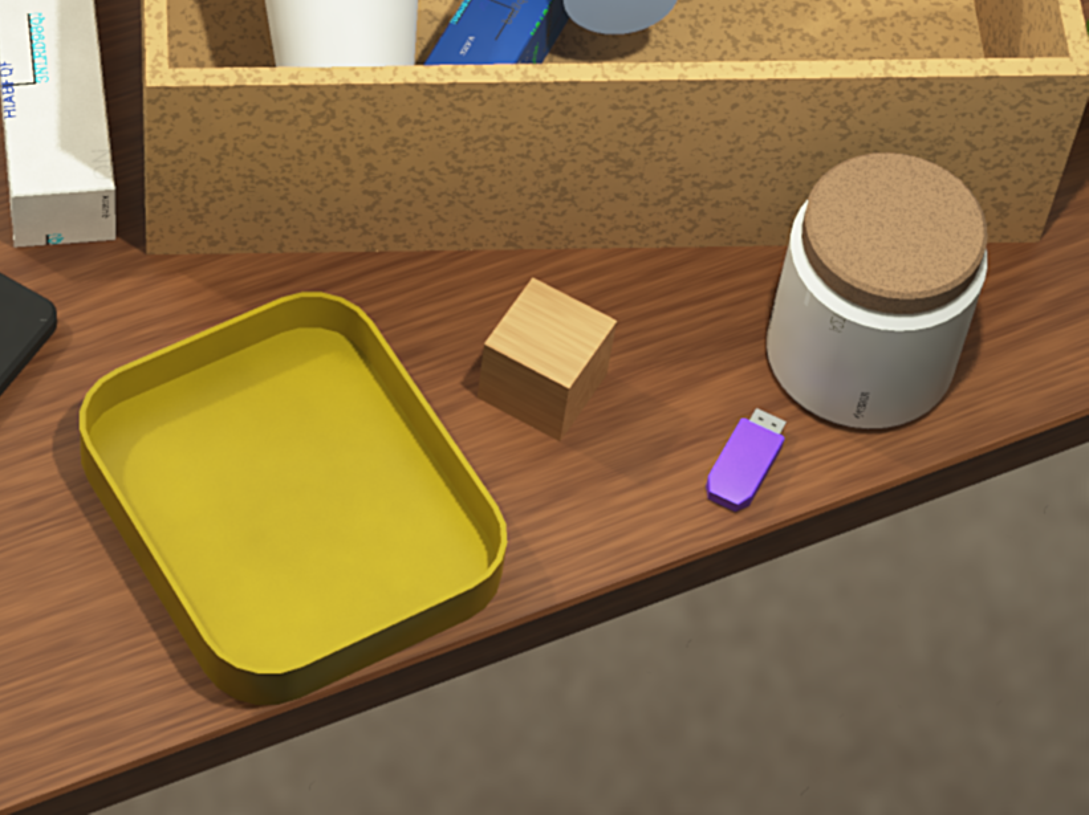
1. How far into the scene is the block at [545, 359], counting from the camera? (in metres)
1.53 m from the camera.
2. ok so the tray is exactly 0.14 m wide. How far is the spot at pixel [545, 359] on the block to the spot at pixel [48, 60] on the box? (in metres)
0.26 m
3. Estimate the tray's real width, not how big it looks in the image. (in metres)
0.14 m
